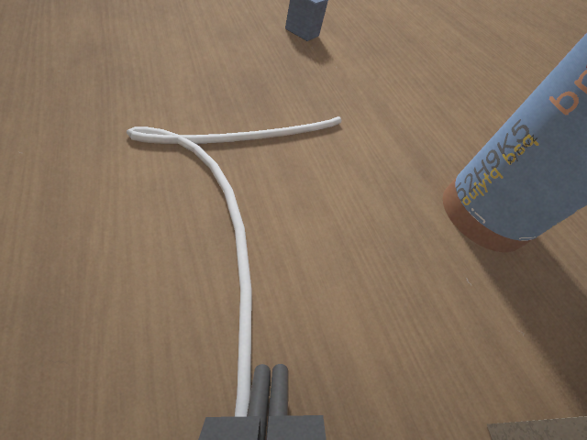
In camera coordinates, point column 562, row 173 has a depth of 15.3 cm.
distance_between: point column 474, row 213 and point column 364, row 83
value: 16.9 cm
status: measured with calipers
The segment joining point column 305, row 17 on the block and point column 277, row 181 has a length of 21 cm.
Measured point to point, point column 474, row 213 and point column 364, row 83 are 16.9 cm apart.
